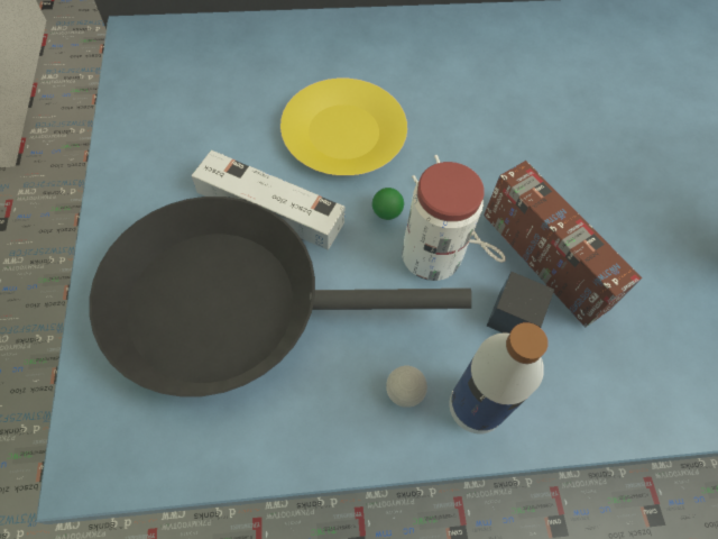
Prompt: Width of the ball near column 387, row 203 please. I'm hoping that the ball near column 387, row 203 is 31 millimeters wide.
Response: 37 millimeters

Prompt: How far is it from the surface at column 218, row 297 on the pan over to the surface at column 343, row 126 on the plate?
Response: 295 millimeters

